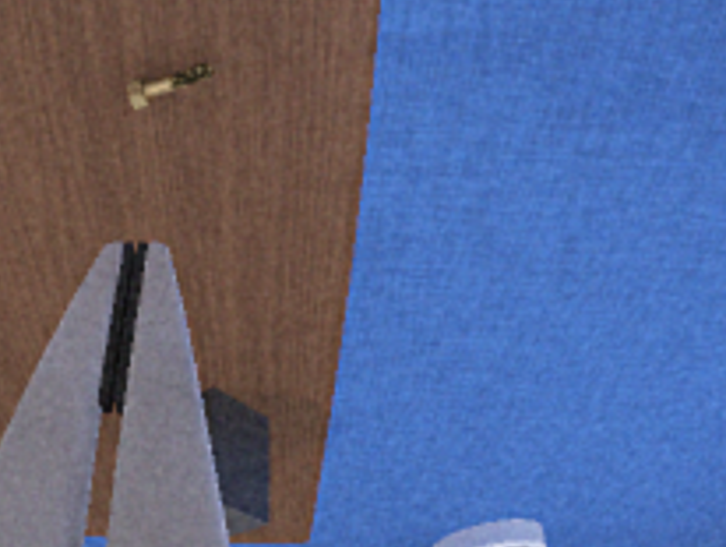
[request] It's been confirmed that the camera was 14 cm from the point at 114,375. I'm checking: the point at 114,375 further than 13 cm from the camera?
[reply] yes
